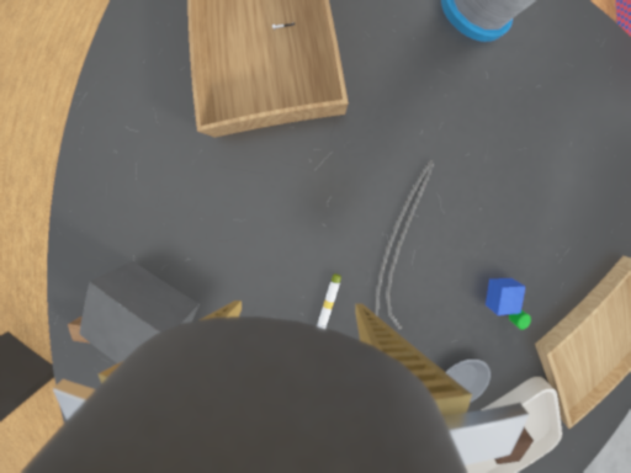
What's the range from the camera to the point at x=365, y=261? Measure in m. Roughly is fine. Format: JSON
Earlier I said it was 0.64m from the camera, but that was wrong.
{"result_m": 0.34}
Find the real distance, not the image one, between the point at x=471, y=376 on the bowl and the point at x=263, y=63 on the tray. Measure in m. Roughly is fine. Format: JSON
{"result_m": 0.46}
